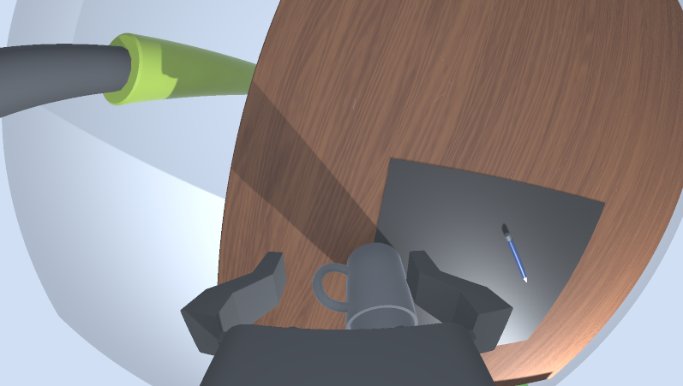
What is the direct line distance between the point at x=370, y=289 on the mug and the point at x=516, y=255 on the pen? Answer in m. roughly 0.221 m
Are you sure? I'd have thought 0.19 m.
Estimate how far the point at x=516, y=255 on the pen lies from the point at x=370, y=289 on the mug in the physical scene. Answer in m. Around 0.221 m.
